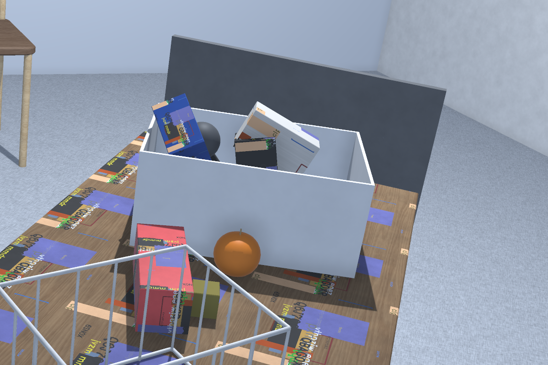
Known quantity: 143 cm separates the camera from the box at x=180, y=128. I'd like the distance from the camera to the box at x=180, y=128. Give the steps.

Depth ≈ 143.0 cm, as given
Answer: 143.0 cm
